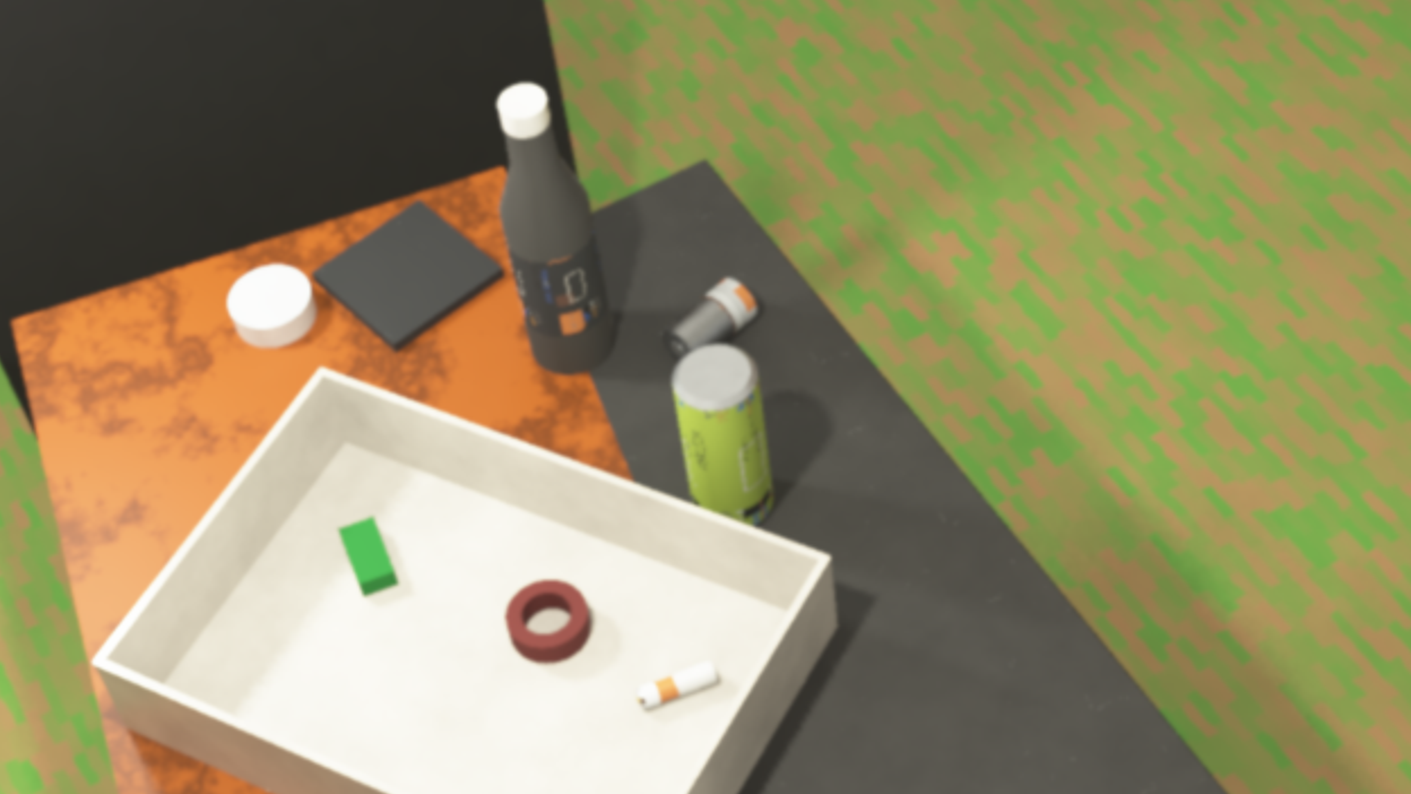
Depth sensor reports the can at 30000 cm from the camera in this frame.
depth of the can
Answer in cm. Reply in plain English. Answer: It looks closer to 158 cm, so I'd double-check that 30000 cm.
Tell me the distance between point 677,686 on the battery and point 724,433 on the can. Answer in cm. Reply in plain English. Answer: Roughly 16 cm.
